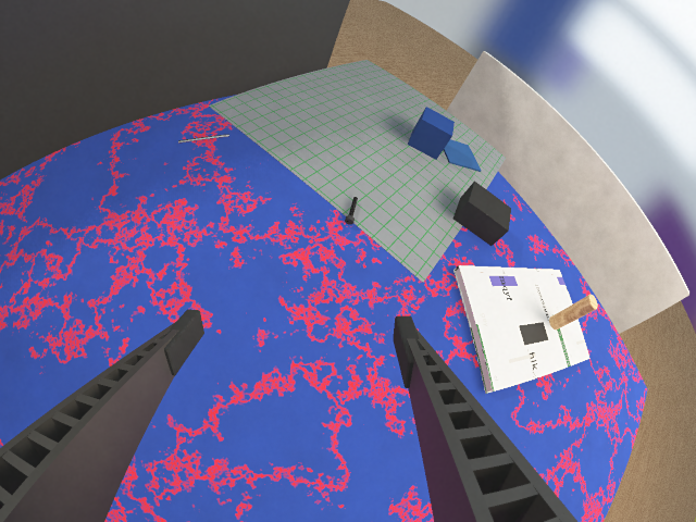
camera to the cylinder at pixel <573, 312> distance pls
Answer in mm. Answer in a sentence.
The camera is separated from the cylinder at pixel <573, 312> by 366 millimetres.

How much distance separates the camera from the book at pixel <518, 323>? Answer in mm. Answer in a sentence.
The z-distance from the camera to the book at pixel <518, 323> is 386 millimetres.

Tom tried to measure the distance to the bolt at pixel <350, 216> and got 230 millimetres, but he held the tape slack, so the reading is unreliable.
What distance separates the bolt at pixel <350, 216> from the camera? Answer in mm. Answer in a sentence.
The bolt at pixel <350, 216> has a depth from the camera of 388 millimetres.

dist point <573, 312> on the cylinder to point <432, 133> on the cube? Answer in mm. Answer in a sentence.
A straight line from point <573, 312> on the cylinder to point <432, 133> on the cube would be 367 millimetres long.

